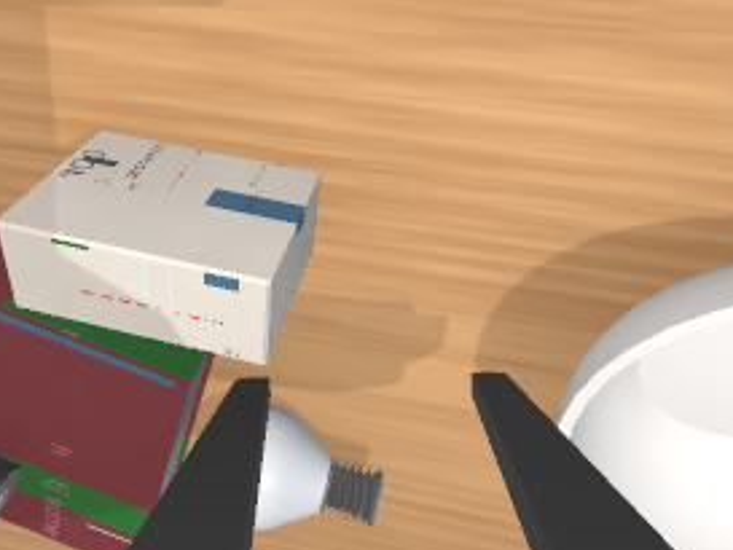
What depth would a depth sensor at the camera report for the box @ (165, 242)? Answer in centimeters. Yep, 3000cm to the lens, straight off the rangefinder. I think there's been a mix-up: it looks like 13cm, not 3000cm.
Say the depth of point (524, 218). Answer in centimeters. Approx. 15.9cm
